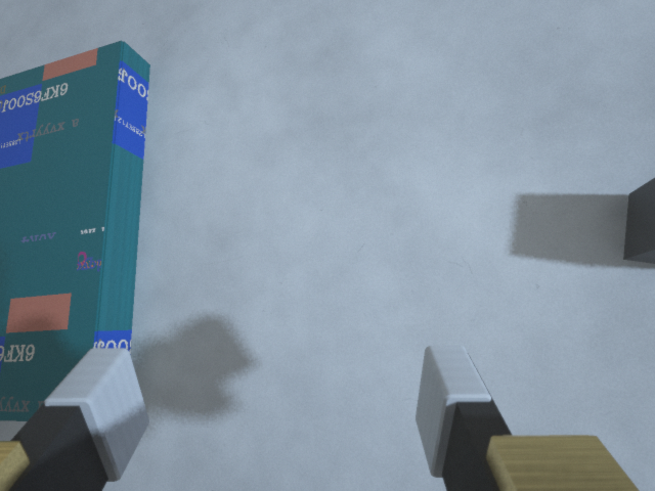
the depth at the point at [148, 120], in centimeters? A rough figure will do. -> 22cm
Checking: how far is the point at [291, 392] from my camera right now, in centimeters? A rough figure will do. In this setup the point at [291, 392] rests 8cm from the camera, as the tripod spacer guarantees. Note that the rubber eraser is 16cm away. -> 8cm
